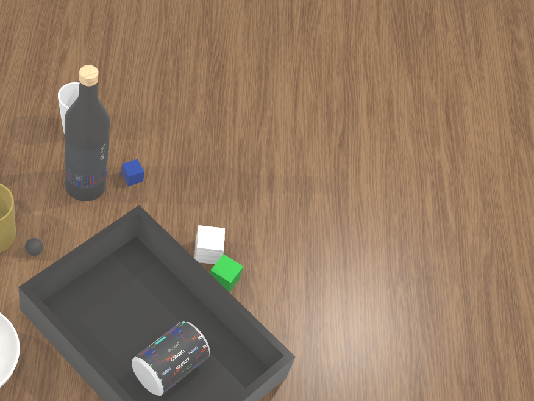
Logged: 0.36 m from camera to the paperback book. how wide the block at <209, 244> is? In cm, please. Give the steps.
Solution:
Depth ≈ 173.1 cm
Endpoints: (195, 243), (223, 246)
Apparent size = √((223 − 195)² + (246 − 243)²) = 28 px
Focal length ≈ 1000 px
Real size = depth × apparent size ÷ focal length = 173.1 × 28 ÷ 1000 = 4.8 cm
